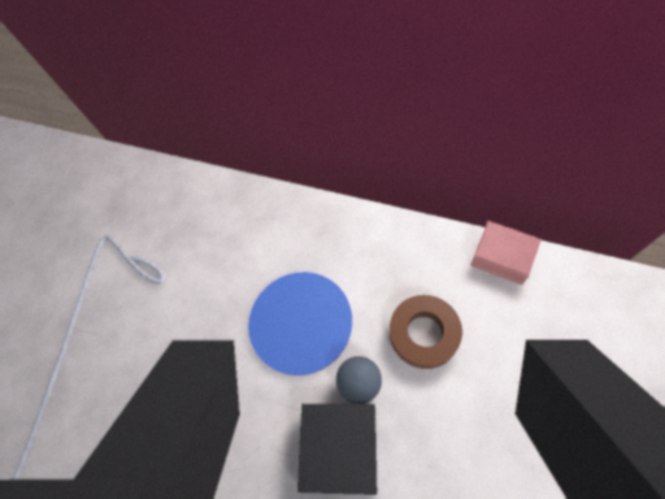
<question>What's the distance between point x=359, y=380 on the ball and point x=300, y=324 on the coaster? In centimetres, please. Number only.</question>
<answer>8.9</answer>
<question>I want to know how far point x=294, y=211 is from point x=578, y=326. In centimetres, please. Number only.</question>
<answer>29.9</answer>
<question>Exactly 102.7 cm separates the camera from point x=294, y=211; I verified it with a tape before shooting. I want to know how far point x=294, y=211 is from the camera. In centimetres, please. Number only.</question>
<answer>102.7</answer>
